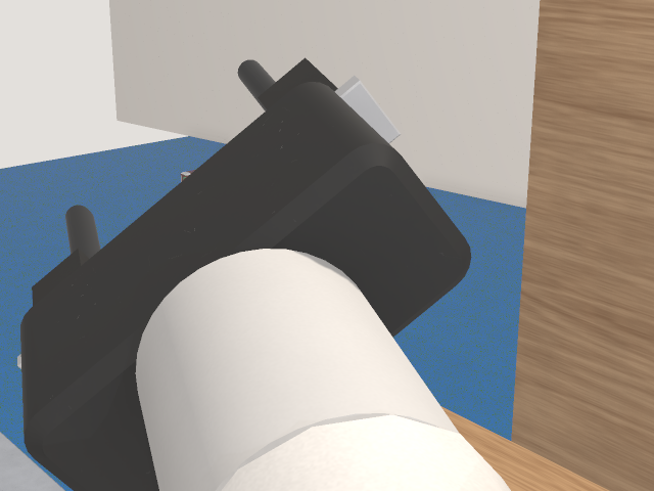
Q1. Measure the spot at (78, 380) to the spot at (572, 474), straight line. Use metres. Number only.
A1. 0.471

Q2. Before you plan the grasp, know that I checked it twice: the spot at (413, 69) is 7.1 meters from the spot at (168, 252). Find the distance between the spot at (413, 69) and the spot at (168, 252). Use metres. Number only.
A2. 7.1

